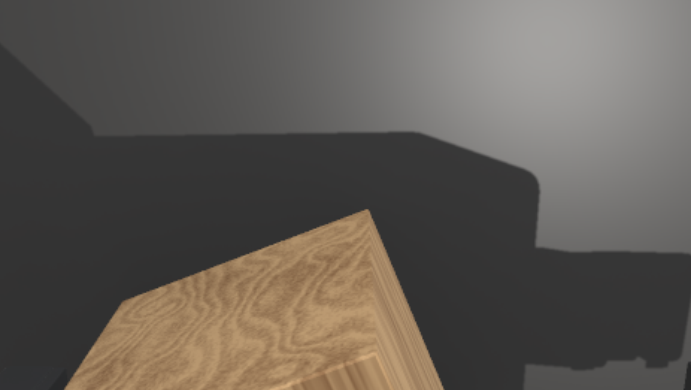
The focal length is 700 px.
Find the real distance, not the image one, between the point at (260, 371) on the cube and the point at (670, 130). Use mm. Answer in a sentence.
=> Taking depth into account, the point at (260, 371) on the cube and the point at (670, 130) are 87 mm apart.
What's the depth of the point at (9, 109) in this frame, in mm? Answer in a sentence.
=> The point at (9, 109) has a depth from the camera of 127 mm.
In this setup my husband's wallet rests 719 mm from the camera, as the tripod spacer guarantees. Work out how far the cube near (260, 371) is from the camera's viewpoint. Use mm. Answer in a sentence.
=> The cube near (260, 371) is at a depth of 91 mm.
